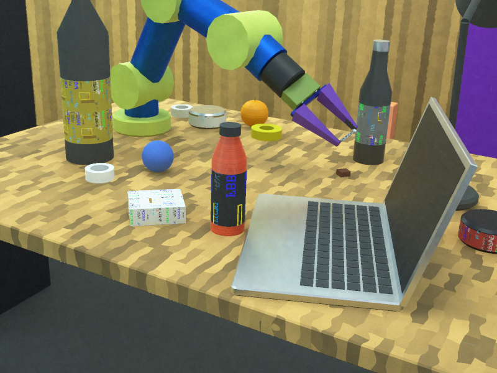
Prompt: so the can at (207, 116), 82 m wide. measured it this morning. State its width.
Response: About 82 millimeters, going by the photo. Is 82 m a typo?

